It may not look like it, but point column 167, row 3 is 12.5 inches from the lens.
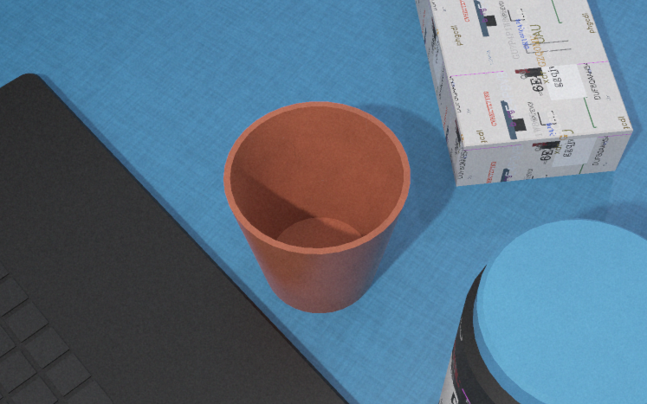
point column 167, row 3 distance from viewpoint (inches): 12.5
